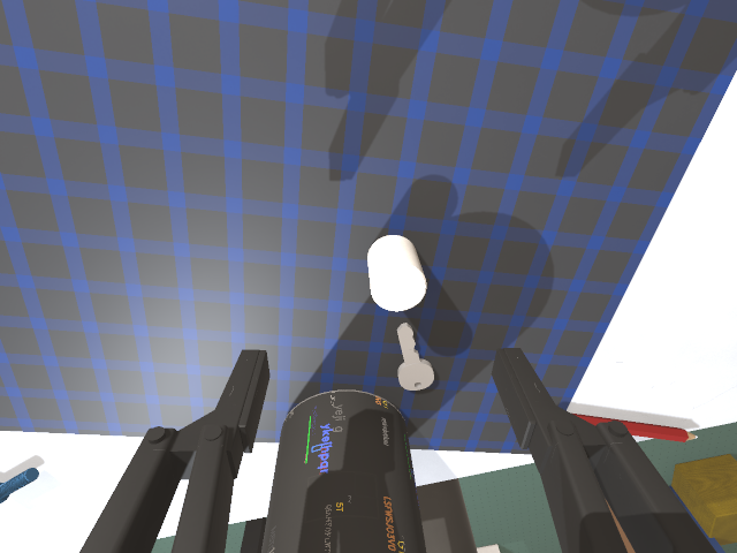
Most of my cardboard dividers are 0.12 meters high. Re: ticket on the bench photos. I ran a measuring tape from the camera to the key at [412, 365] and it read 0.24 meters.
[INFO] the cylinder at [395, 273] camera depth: 0.18 meters
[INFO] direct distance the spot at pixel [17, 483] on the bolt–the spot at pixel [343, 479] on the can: 0.22 meters
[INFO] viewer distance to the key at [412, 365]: 0.24 meters
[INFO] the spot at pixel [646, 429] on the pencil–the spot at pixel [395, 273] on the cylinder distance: 0.22 meters
